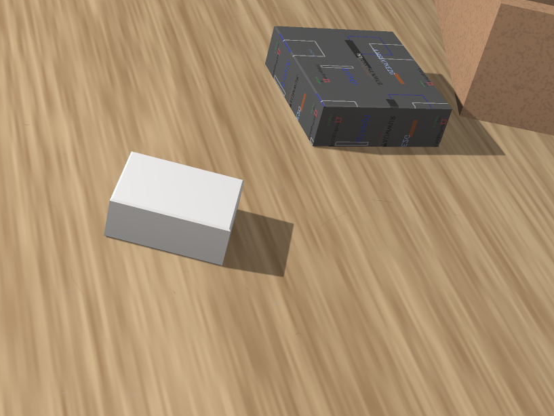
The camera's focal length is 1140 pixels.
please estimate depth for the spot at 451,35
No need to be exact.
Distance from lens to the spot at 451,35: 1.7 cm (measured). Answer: About 74 cm, going by the photo. Is 1.7 cm a typo?
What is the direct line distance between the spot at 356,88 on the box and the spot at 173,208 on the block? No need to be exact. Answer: roughly 16 cm
